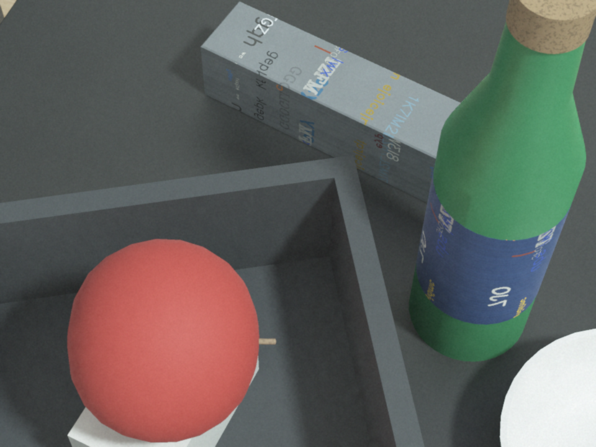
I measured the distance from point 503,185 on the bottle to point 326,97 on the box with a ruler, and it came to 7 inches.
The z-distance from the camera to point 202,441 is 20 inches.
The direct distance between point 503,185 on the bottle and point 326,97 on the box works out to 7 inches.
